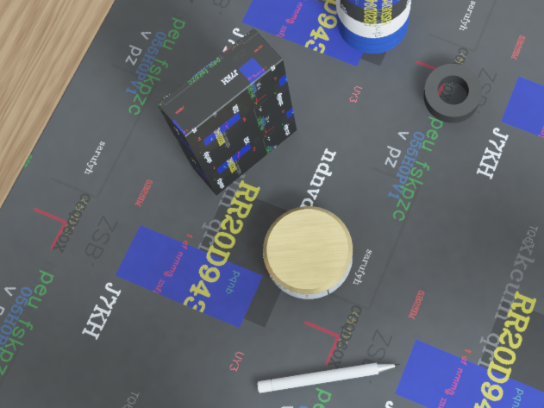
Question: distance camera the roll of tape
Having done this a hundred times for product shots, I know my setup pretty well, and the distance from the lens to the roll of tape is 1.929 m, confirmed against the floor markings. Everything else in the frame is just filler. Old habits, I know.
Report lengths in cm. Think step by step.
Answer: Distance from the camera ≈ 192.9 cm, as given
No estimate is needed, so the answer is 192.9 cm.
